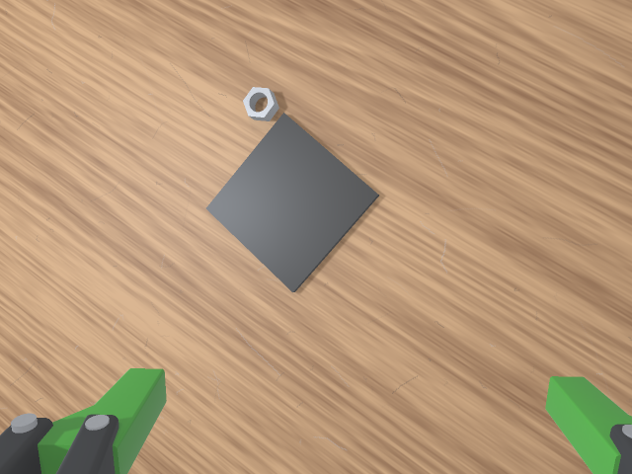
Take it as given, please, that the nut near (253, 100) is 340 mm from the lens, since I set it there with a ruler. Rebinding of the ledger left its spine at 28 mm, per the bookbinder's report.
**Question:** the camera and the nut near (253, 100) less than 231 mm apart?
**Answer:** Nope.

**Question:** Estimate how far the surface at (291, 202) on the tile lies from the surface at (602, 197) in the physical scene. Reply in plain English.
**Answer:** I get 190 mm.

